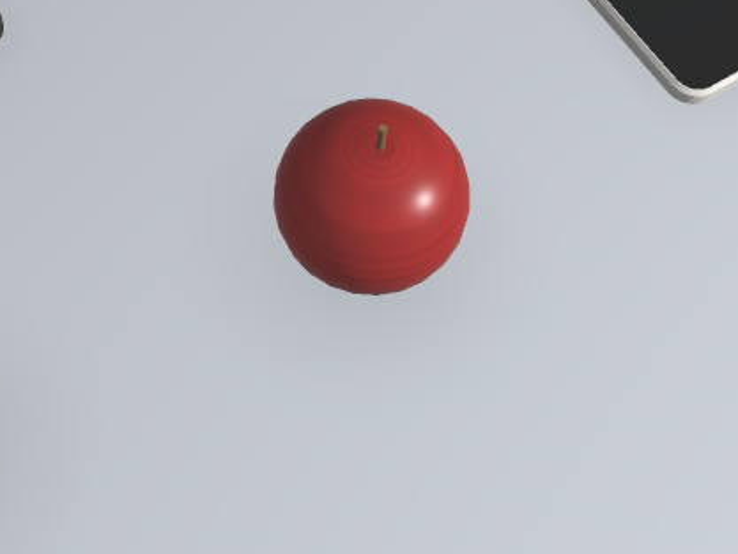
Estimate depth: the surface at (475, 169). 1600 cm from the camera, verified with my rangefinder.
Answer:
About 47.6 cm, going by the photo. Is 1600 cm a typo?
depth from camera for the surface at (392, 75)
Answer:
49.3 cm
